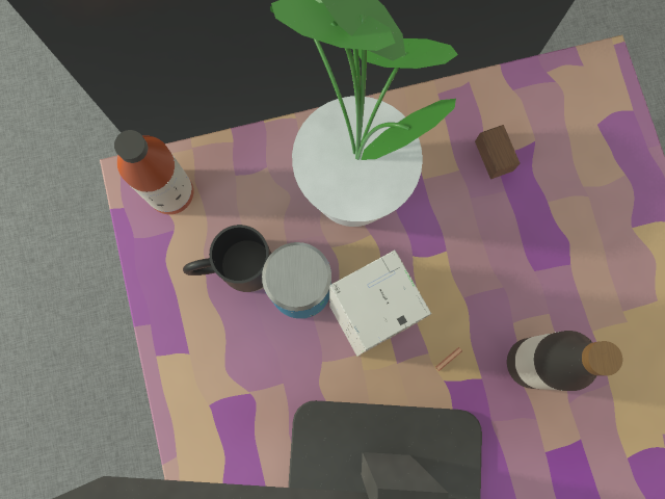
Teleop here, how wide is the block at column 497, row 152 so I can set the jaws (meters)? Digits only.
0.037

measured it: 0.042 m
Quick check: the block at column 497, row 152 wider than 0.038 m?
yes

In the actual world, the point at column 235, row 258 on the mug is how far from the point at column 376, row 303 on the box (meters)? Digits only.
0.307

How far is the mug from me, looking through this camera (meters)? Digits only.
0.996

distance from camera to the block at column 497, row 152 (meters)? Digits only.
0.987

